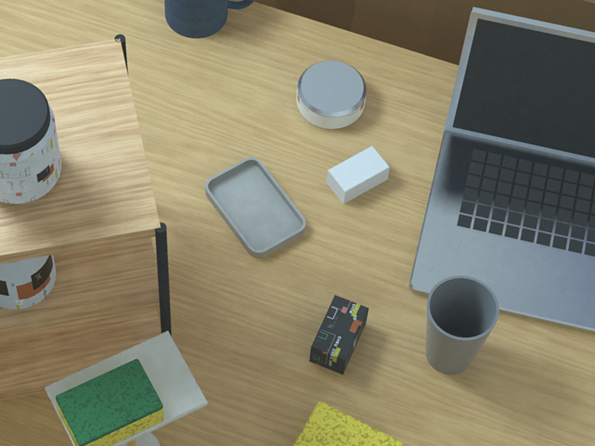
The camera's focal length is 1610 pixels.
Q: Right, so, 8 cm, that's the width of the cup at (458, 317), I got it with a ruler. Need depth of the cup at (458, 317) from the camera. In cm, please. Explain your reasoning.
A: Physical span = 8.0 cm, as given
Endpoints: (426, 306), (484, 341)
Span in the image = √((484 − 426)² + (341 − 306)²) = 68 px
Distance = focal length × physical span ÷ span in the image = 1610 × 8.0 ÷ 68 = 189.4 cm
